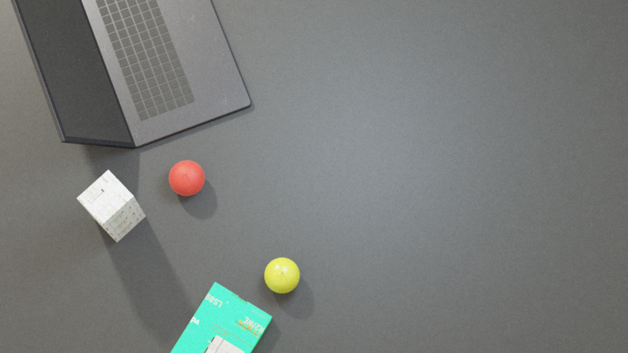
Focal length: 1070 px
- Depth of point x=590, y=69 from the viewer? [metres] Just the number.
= 2.12
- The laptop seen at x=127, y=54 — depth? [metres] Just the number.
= 2.08
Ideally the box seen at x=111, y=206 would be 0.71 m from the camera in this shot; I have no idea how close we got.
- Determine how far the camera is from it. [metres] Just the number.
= 1.84
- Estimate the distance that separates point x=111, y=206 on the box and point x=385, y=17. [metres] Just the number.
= 0.68
